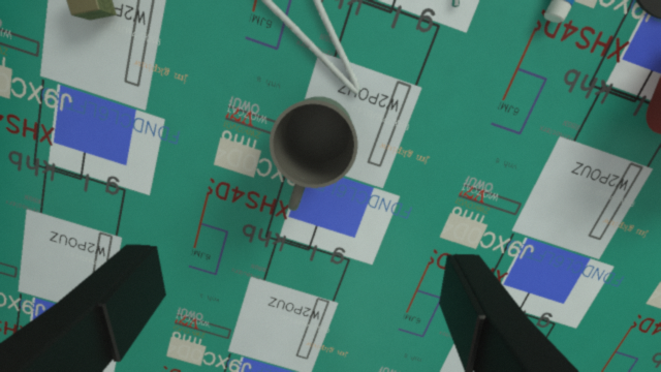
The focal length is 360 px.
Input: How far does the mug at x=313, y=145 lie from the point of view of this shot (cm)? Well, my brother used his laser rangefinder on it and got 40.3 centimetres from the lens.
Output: 40.3 centimetres.
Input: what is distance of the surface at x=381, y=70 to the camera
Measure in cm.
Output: Around 38.4 centimetres.
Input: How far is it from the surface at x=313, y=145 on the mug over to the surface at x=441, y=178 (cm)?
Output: Around 15.3 centimetres.
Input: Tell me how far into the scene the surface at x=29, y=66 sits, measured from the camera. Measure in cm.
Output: Around 39 centimetres.
